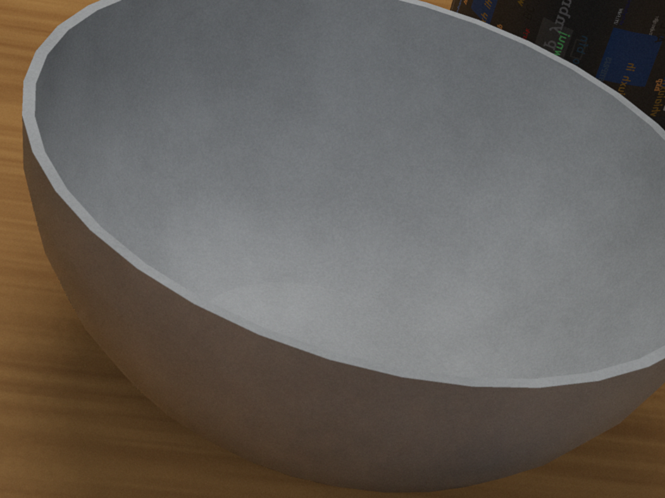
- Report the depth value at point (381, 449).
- Roughly 452mm.
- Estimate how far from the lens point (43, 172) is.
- That's 464mm.
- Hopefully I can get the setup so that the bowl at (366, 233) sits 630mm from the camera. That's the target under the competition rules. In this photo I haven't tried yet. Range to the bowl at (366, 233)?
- About 586mm.
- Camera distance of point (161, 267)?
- 554mm or so.
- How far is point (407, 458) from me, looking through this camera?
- Around 456mm.
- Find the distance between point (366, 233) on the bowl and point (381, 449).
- Somewhere around 142mm.
